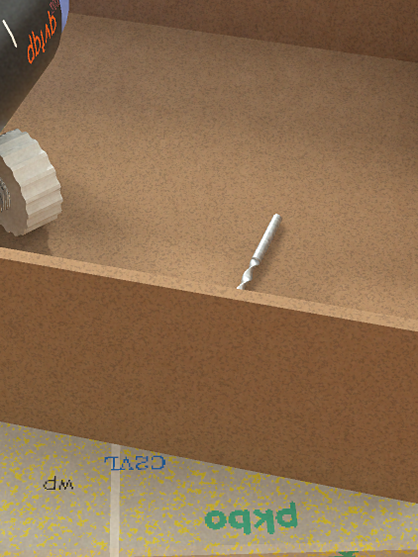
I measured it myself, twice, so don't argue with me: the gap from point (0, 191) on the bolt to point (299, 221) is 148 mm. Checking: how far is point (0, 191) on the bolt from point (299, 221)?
148 mm

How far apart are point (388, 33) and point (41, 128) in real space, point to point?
210 mm

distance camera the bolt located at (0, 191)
614 mm

